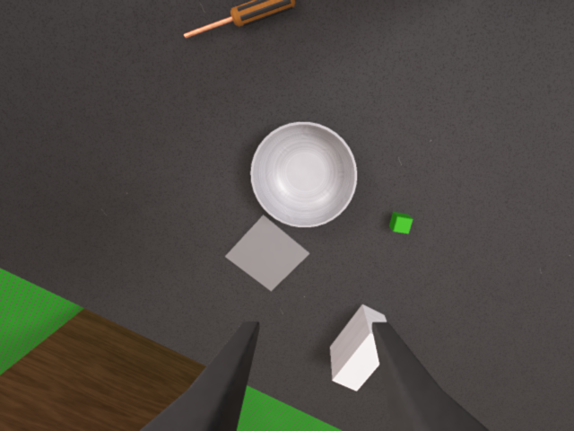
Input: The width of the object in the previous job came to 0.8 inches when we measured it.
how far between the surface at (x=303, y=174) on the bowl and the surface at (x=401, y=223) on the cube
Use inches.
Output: Approximately 6.6 inches.
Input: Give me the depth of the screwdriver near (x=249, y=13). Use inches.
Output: Maybe 13.1 inches.
